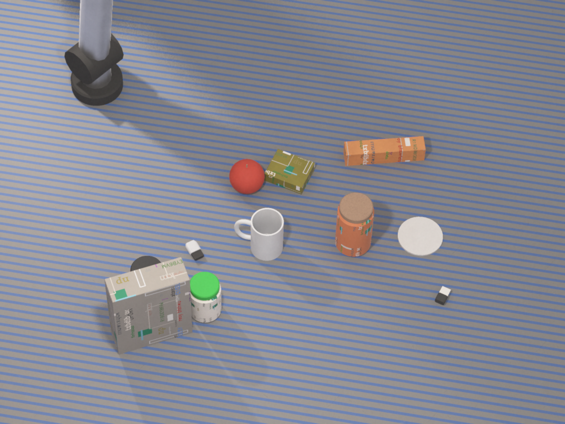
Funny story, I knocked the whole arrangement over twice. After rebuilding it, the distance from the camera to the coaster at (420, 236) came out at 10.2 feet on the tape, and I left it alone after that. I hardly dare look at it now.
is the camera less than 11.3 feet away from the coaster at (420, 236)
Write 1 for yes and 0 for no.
1

